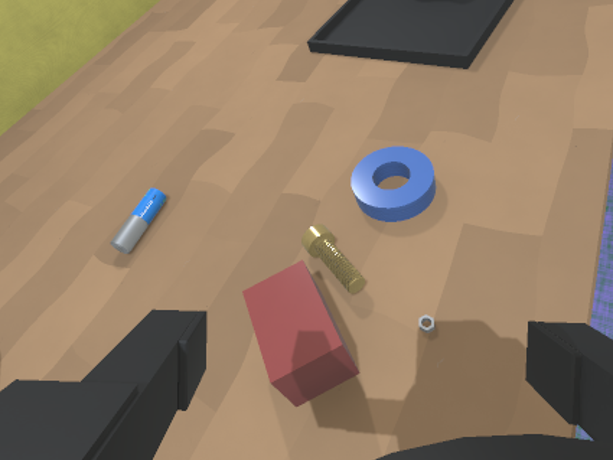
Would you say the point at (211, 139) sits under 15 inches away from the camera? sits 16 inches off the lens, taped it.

Nope

